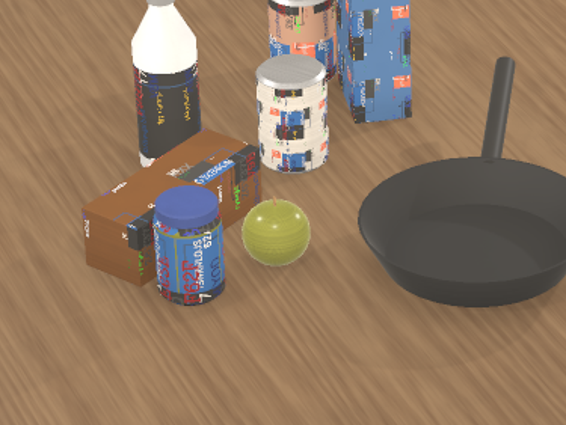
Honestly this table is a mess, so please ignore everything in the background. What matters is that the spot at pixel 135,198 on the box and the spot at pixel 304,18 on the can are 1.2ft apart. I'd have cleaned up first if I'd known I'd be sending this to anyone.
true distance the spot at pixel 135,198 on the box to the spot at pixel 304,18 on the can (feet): 1.2
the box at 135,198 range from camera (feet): 9.2
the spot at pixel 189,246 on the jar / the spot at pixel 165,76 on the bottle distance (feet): 0.8
